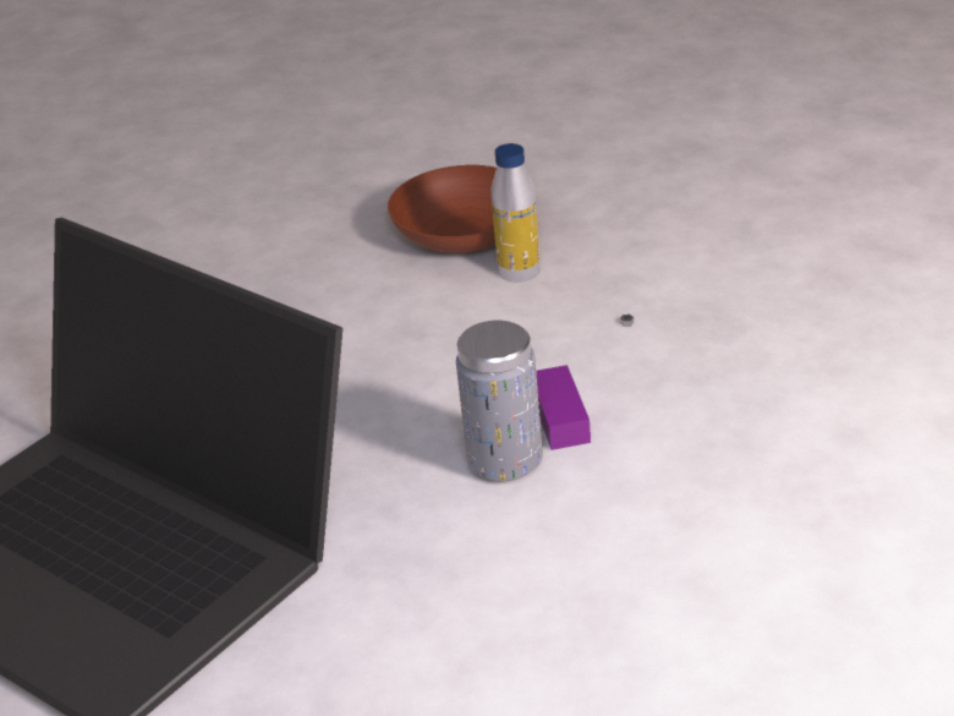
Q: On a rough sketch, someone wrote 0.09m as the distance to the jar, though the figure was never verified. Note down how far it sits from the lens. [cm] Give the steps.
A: Real size ≈ 6.6 cm
Endpoints: (461, 403), (537, 397)
Size in pixels = √((537 − 461)² + (403 − 397)²) = 76 px
Focal length ≈ 1630 px
Distance = focal length × real size / size in pixels = 1630 × 6.6 / 76 = 141.6 cm
